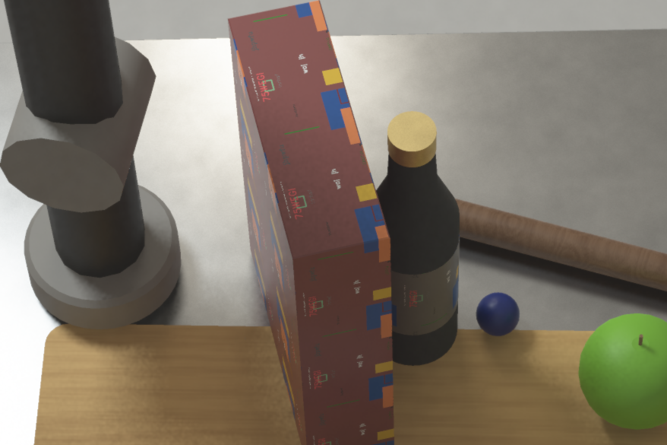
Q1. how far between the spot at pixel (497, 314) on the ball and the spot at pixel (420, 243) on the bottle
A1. I'd say 0.4 feet.

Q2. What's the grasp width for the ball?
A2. Approximately 0.1 feet.

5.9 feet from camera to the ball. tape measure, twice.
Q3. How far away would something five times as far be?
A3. That would be 29.5 feet.

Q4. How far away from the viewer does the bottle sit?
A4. The camera is 5.5 feet from the bottle.

